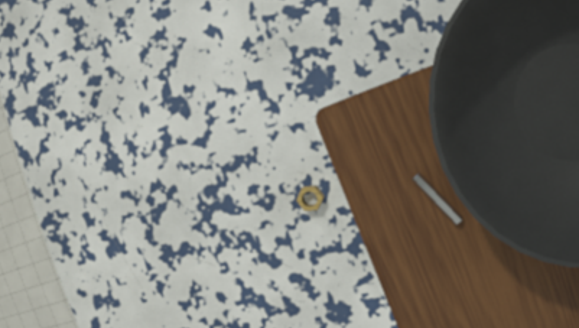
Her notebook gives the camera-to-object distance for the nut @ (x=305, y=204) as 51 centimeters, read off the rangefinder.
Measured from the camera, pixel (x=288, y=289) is 52.9 centimeters away.
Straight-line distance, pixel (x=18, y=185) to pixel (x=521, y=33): 147.2 centimeters.
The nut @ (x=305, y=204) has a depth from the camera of 51 centimeters.
